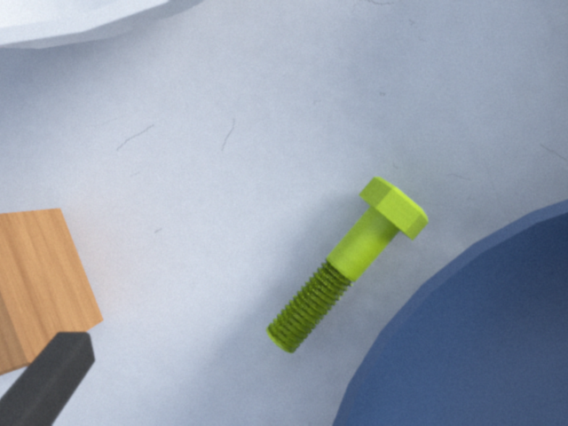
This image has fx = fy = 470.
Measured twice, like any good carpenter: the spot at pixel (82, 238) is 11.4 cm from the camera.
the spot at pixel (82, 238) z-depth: 11.4 cm
